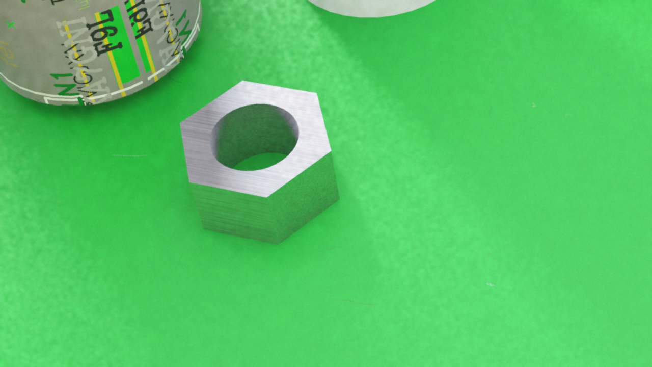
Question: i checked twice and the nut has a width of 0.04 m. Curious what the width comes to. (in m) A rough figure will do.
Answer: 0.04 m

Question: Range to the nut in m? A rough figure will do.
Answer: 0.41 m

